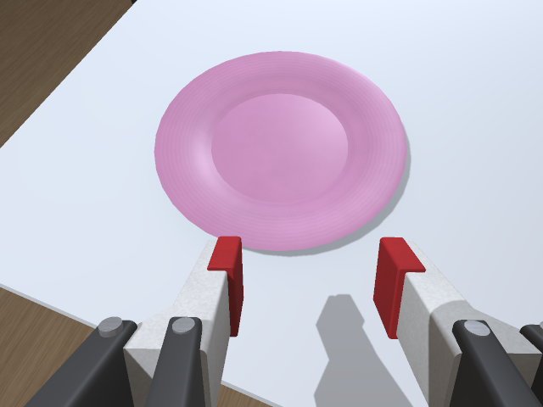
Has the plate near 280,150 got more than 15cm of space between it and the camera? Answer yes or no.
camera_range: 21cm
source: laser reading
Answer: yes
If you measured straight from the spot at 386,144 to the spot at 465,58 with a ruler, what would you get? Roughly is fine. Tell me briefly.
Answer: 11cm
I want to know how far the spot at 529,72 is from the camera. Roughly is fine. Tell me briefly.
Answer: Depth: 24cm.
